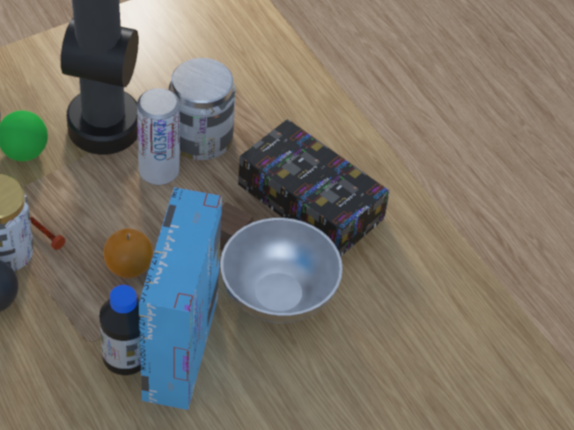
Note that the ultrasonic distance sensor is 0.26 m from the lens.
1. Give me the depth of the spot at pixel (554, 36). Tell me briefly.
The camera is 3.35 m from the spot at pixel (554, 36).
